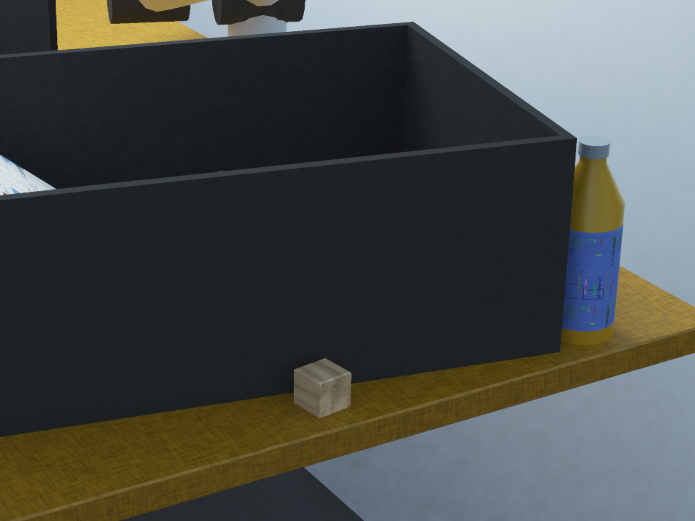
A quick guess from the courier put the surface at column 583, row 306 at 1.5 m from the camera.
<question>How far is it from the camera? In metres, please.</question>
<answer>1.66 m.</answer>
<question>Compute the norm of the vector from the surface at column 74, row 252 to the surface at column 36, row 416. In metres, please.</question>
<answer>0.16 m.</answer>
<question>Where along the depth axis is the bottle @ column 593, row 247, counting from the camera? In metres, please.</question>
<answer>1.64 m.</answer>
